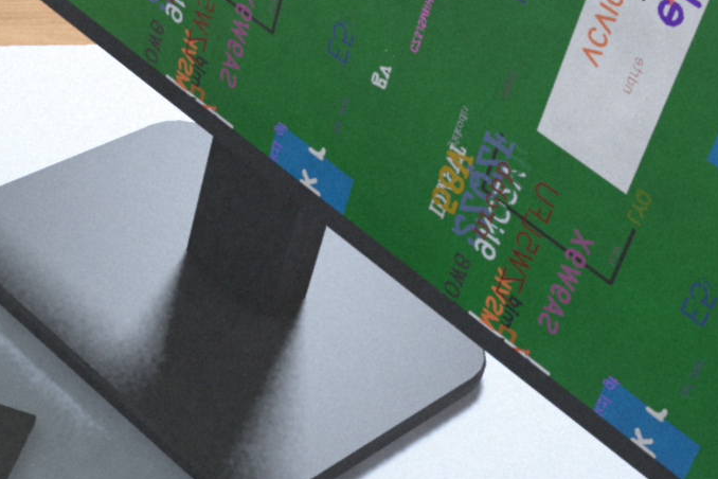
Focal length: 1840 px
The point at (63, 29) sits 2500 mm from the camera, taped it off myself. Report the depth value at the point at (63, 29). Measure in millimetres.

2500 mm from the camera.

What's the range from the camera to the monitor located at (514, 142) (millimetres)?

The depth is 813 mm.

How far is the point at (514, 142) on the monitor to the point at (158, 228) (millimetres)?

I get 279 mm.

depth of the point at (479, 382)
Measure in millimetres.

The depth is 999 mm.

